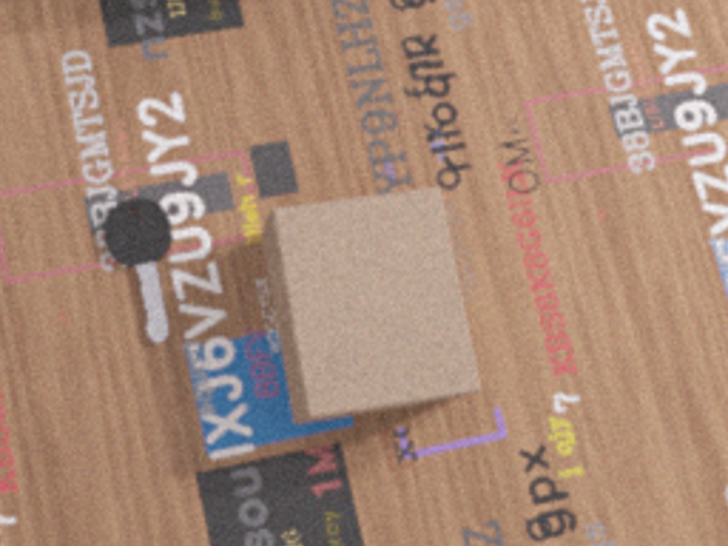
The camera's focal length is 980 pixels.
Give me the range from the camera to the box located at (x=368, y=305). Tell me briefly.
I'd say 331 millimetres.
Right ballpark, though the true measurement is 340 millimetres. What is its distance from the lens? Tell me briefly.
340 millimetres from the camera.
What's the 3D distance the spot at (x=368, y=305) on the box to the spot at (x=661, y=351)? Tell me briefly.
Straight line: 126 millimetres.
